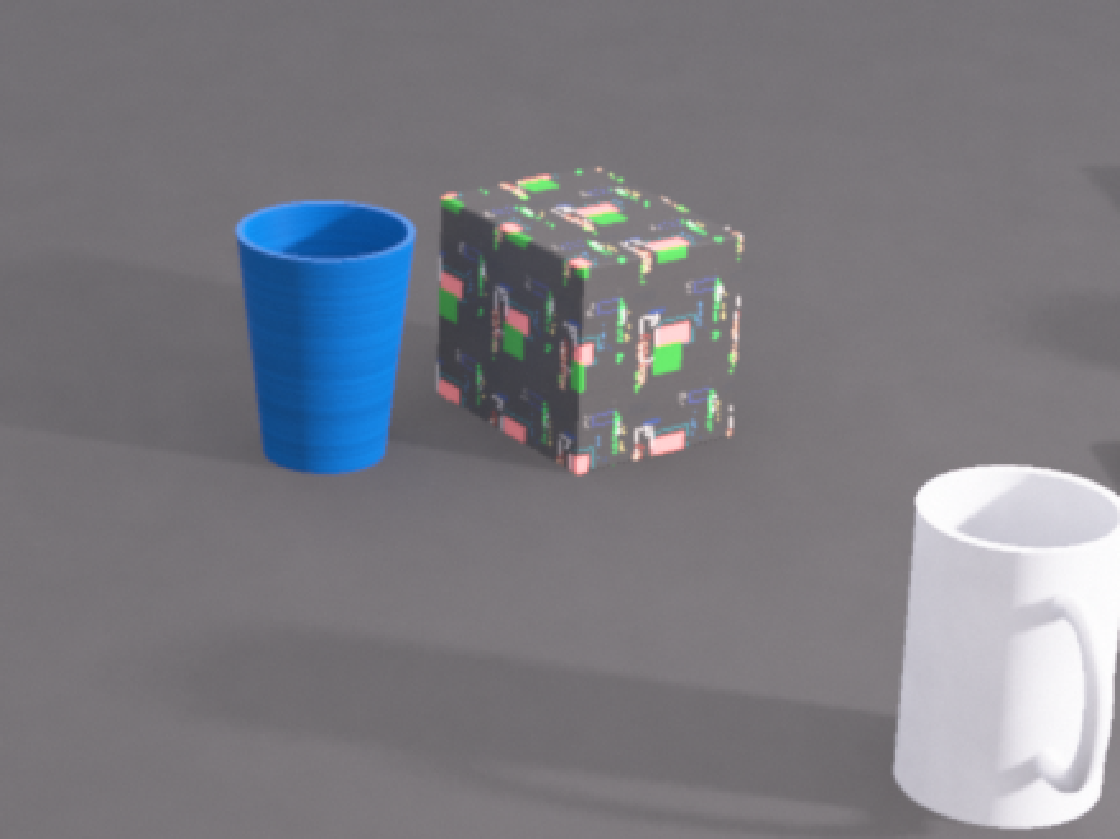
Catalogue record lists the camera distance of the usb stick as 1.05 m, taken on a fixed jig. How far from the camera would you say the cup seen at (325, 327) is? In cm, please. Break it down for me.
True size ~ 12.5 cm
Endpoints: (326, 202), (326, 473)
Apparent size = 473 - 202 = 271 px
Focal length ~ 3450 px
Distance from the camera = focal length * true size / apparent size = 3450 * 12.5 / 271 = 159.1 cm
